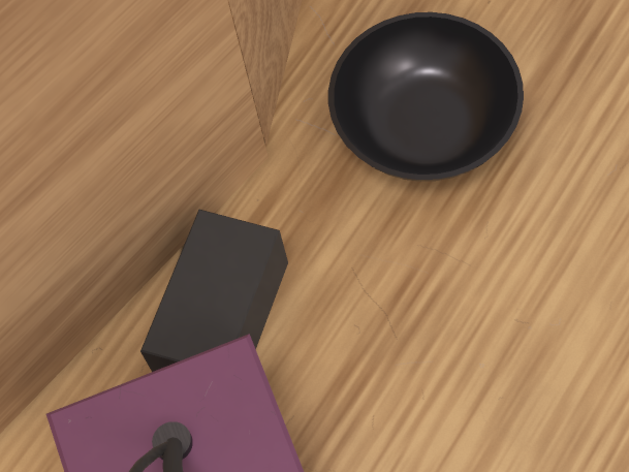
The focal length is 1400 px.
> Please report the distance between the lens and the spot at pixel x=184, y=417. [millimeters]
603 mm
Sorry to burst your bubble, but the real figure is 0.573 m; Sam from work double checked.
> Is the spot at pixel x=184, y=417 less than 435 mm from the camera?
no
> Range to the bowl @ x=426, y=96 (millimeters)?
713 mm
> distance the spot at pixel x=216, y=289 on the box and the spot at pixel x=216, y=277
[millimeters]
6 mm
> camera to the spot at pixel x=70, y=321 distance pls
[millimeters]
646 mm
